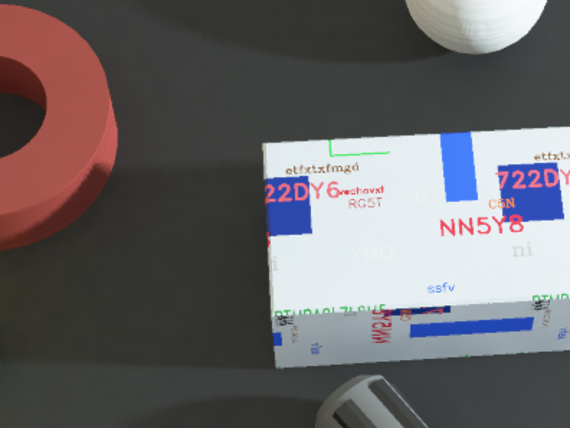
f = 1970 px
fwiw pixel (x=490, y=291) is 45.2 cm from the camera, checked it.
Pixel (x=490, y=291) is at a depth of 45.2 cm.
